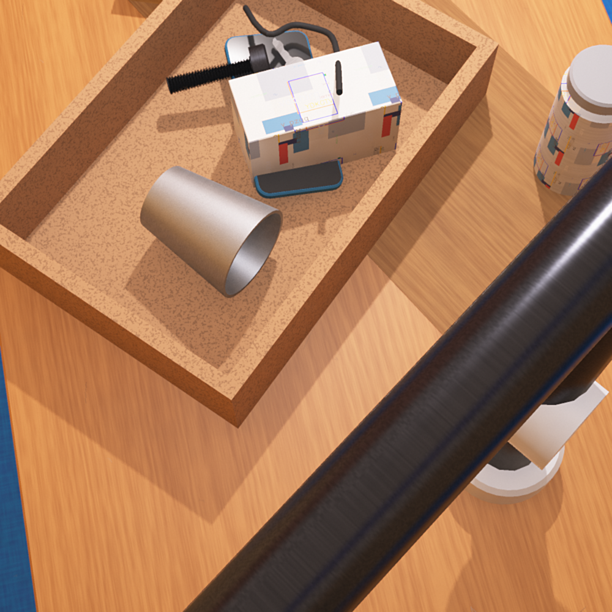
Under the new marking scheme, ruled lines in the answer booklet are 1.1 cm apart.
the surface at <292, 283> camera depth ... 91.3 cm
